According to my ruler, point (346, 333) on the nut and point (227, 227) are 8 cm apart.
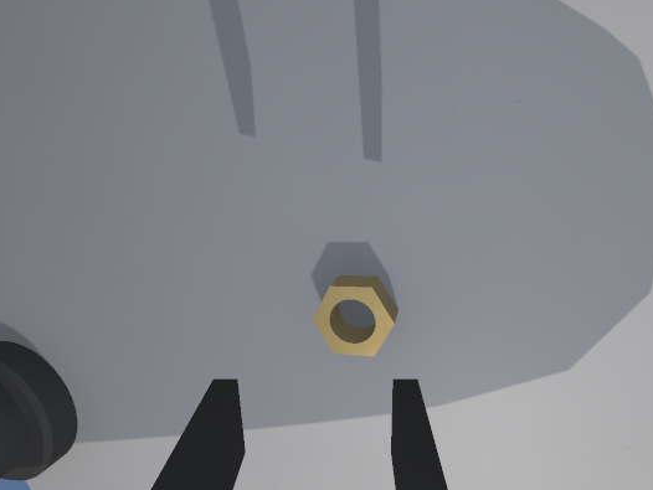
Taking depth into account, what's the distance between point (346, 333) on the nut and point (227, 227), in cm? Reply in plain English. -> Straight line: 8 cm.
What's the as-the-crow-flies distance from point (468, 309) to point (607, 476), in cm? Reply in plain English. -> 10.2 cm
